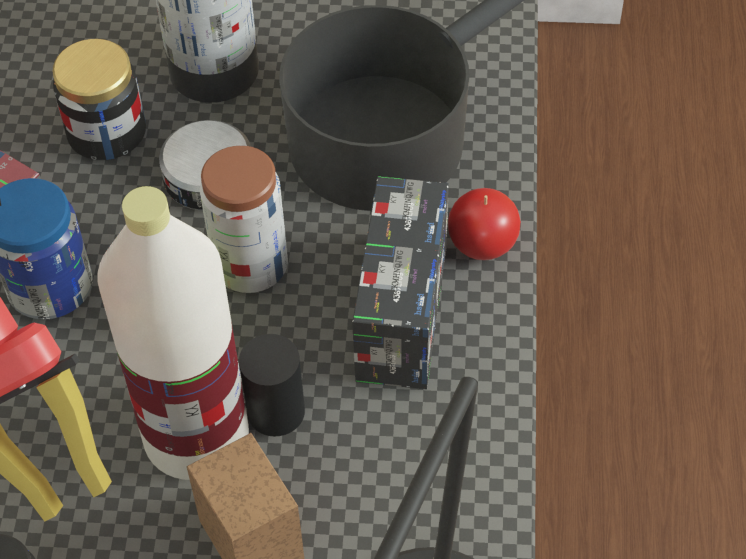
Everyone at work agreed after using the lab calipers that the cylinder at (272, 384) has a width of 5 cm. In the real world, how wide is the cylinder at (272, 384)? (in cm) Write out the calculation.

Physical size ≈ 5.0 cm (from the question)
There's nothing to calculate: the width is 5.0 cm.
